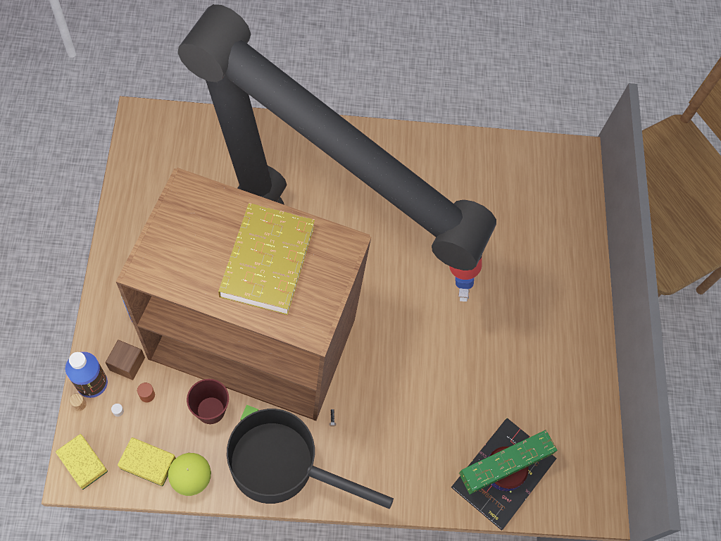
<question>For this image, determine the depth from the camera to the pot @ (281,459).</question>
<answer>1.83 m</answer>
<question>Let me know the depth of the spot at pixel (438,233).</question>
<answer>1.62 m</answer>
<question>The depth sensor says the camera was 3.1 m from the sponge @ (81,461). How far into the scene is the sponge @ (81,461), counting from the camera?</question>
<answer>3.1 m</answer>
